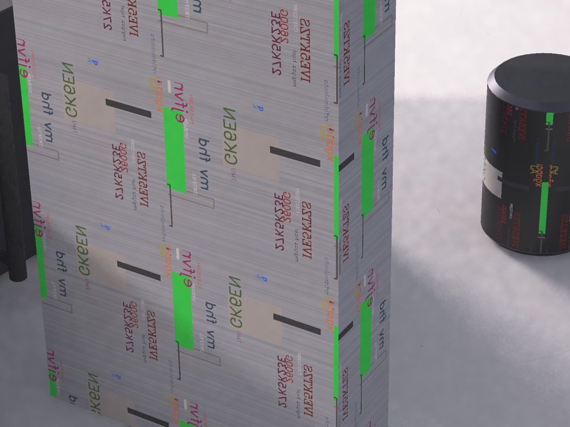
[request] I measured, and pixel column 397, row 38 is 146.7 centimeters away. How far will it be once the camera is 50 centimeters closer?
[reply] 96.7 centimeters
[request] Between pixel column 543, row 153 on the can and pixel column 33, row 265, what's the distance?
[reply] 32.6 centimeters
